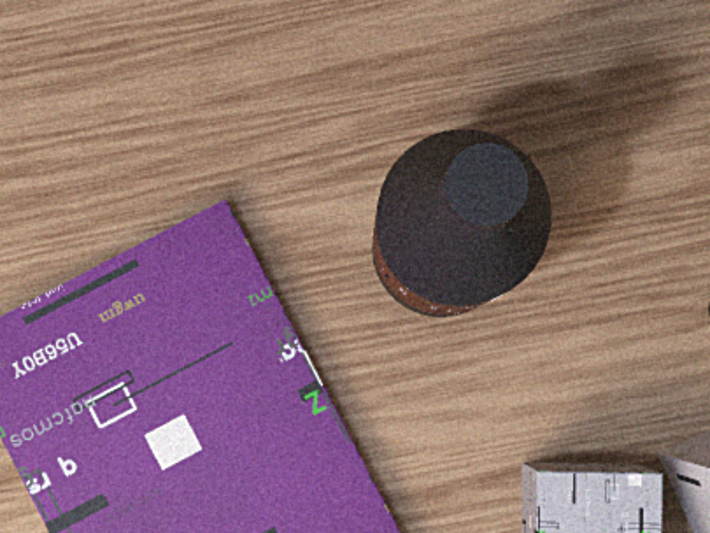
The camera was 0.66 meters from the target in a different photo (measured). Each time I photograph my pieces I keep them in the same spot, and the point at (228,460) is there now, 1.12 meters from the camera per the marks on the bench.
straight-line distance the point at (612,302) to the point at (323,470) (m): 0.25
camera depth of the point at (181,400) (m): 1.12
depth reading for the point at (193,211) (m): 1.16
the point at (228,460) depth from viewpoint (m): 1.12
